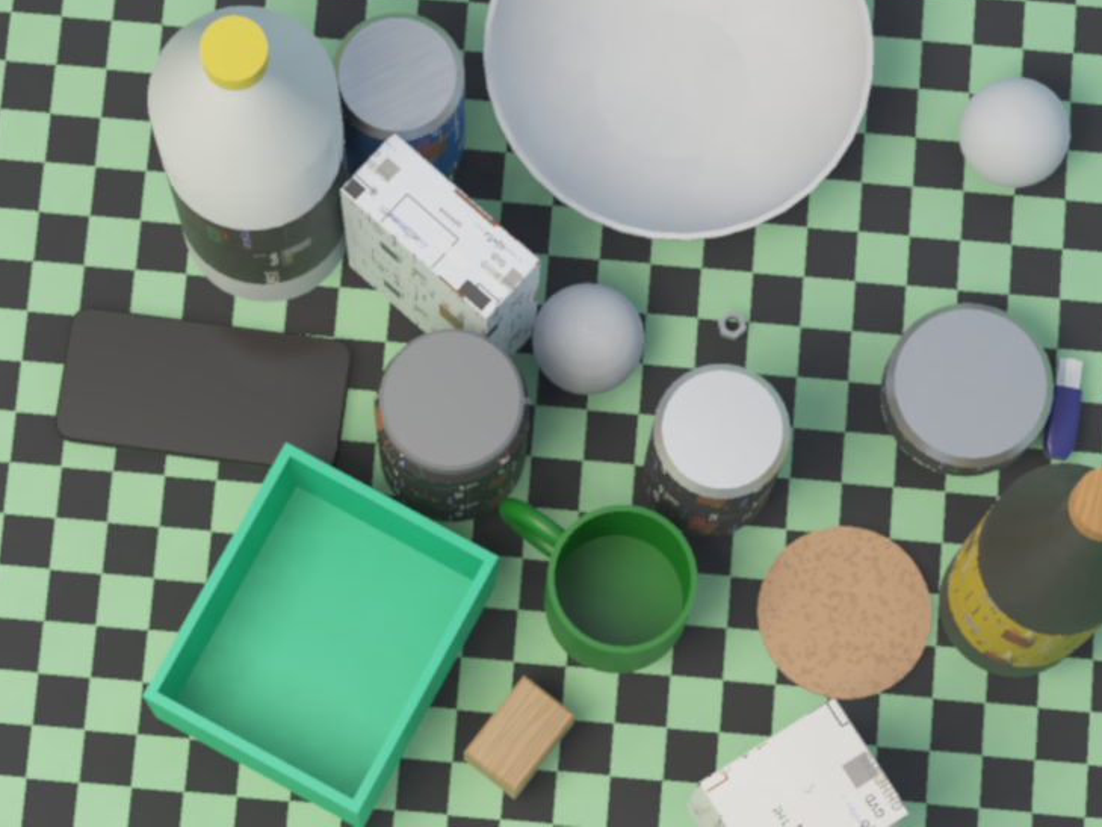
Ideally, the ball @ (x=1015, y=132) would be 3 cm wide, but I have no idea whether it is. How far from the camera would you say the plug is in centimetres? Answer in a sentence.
I'd say 199 cm.
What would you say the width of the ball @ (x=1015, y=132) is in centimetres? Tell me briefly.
About 6 cm.
